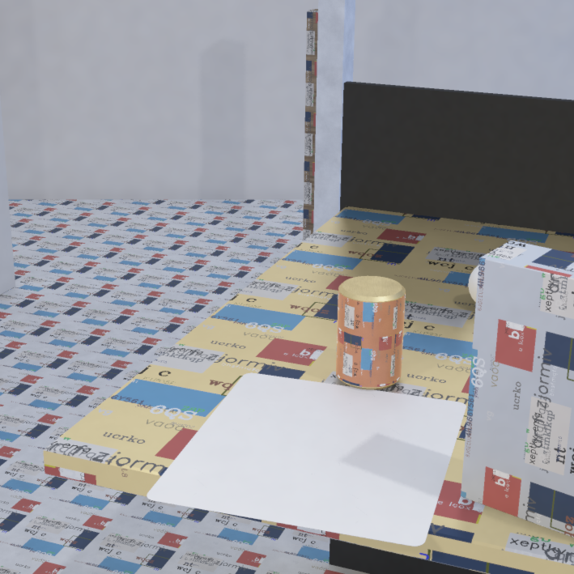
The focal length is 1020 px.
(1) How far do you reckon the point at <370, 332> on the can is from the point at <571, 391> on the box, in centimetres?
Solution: 30.9 cm
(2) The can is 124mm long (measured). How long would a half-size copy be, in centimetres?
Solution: That comes to 6.2 cm.
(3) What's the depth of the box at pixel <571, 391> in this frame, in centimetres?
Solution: 82.9 cm from the camera.
